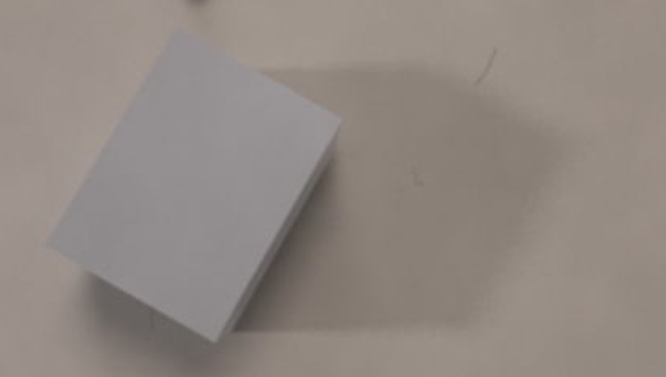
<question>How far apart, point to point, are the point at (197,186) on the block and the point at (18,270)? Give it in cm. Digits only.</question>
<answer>6.1</answer>
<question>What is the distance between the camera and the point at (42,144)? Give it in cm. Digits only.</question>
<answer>18.8</answer>
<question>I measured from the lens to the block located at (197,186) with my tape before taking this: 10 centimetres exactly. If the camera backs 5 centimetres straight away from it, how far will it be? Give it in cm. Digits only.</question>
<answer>15</answer>
